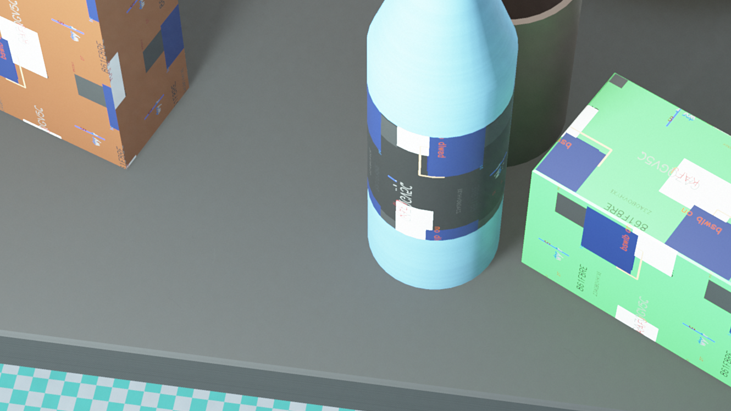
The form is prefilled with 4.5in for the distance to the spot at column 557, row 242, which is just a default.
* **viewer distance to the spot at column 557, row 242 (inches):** 32.7
